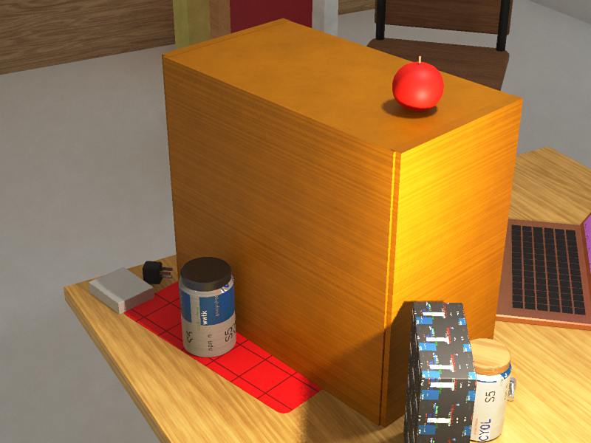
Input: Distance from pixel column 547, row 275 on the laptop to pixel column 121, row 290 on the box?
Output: 0.7 m.
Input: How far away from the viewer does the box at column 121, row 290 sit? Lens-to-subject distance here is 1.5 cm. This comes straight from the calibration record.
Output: It looks closer to 1.5 m, so I'd double-check that 1.5 cm.
